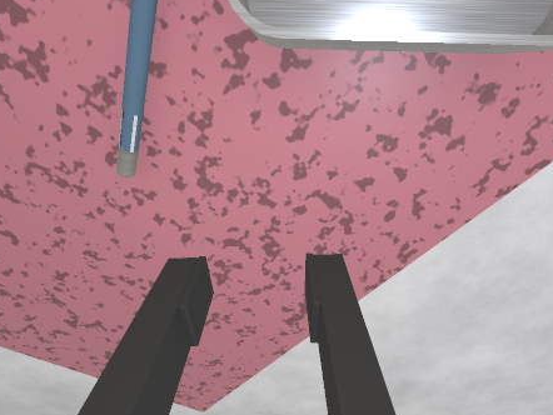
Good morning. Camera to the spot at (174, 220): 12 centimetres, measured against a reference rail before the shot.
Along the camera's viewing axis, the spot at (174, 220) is 12 centimetres out.
